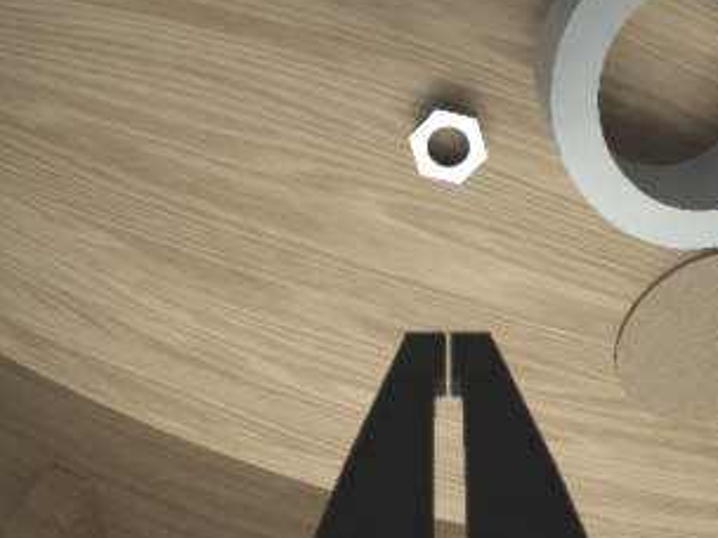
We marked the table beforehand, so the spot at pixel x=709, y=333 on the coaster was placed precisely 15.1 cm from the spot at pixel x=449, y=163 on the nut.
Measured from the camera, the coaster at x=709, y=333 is 22.5 cm away.
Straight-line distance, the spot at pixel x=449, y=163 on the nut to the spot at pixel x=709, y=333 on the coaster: 15.1 cm.
